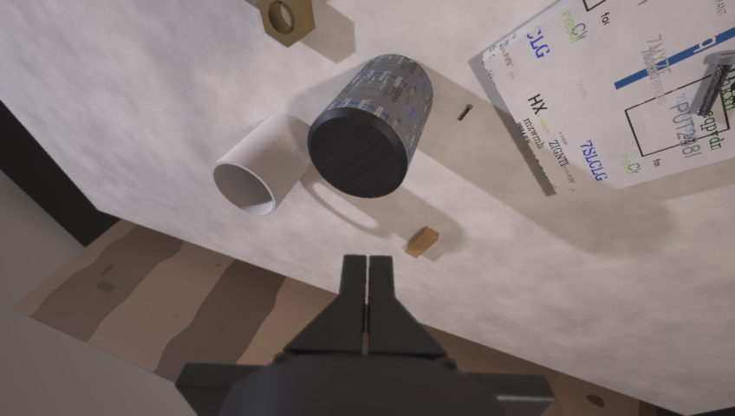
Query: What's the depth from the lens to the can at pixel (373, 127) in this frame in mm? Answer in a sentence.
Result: Its depth is about 179 mm.
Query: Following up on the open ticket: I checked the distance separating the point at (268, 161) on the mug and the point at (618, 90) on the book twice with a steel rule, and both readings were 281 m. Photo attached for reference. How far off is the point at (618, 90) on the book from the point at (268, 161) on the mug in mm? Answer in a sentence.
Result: About 281 mm, going by the photo. Is 281 m a typo?
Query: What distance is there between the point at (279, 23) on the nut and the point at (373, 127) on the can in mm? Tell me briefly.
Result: Roughly 157 mm.
